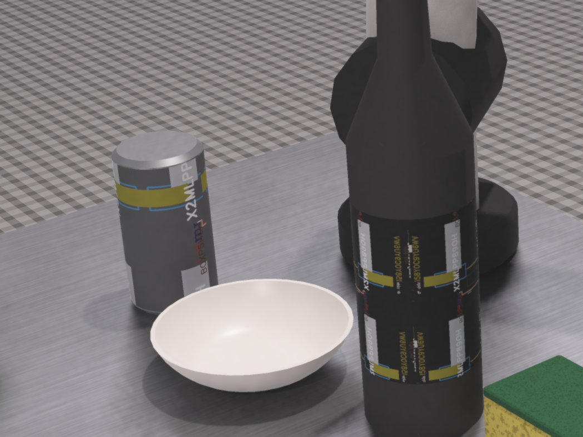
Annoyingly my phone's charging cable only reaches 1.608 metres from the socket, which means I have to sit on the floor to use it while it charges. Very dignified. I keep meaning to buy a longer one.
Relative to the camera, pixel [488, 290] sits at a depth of 1.186 metres.
